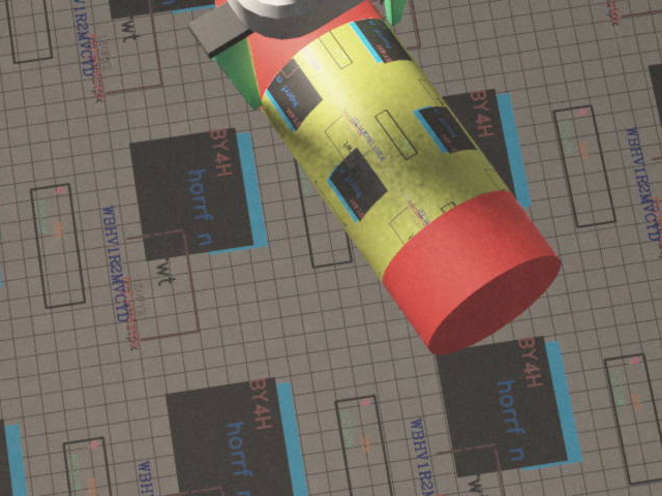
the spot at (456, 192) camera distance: 119.8 cm.
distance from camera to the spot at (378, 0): 245.3 cm.
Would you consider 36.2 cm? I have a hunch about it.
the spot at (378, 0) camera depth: 245.3 cm.
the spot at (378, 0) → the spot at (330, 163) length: 124.8 cm.
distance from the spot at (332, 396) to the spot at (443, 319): 113.9 cm.
